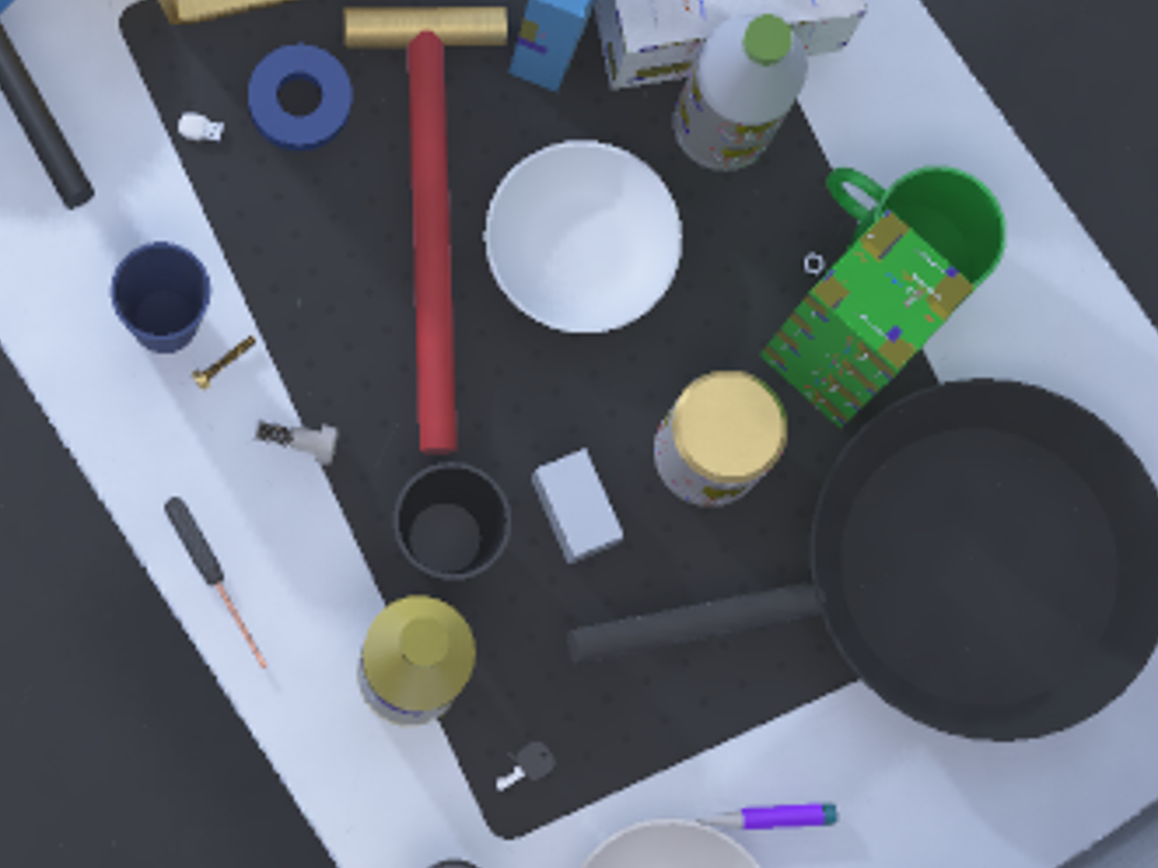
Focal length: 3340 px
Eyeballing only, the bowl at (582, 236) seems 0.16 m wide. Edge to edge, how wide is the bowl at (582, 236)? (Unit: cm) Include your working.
Depth ≈ 226.5 cm
Edges: (488, 236), (680, 236)
Apparent size = 680 - 488 = 192 px
True size = depth * apparent size / focal length = 226.5 * 192 / 3340 = 13.0 cm
